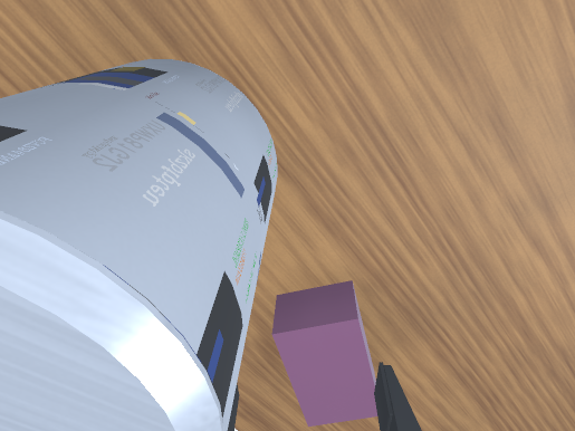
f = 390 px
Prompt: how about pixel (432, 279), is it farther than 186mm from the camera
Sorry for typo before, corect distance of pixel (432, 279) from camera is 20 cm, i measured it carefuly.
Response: yes

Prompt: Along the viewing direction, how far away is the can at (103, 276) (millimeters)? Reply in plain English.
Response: The depth is 50mm.

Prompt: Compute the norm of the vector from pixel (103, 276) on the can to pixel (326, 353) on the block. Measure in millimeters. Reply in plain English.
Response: It comes to 156mm.

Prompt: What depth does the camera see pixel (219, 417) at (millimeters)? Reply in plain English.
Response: Depth: 63mm.

